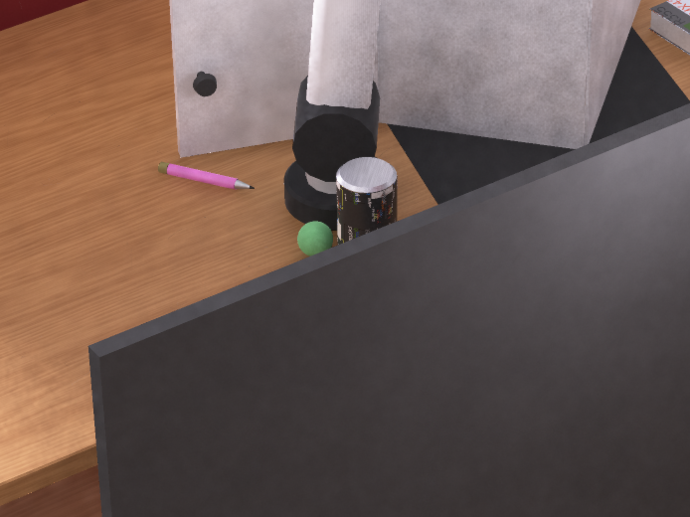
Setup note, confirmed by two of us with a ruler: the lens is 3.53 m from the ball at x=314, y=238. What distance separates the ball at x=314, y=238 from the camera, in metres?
The camera is 3.53 m from the ball at x=314, y=238.
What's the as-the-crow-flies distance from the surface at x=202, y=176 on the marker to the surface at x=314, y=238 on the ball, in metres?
It comes to 0.2 m.
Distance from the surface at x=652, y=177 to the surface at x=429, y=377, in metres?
I get 0.29 m.
